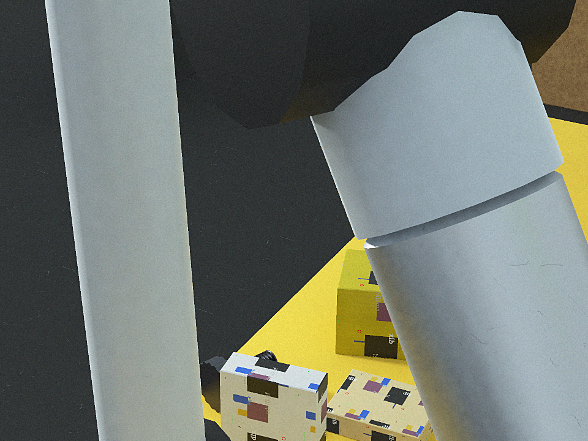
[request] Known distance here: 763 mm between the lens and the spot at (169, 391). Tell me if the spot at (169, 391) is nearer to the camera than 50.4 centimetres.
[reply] No
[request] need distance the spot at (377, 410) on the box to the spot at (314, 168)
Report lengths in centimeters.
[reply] 257.4 centimetres
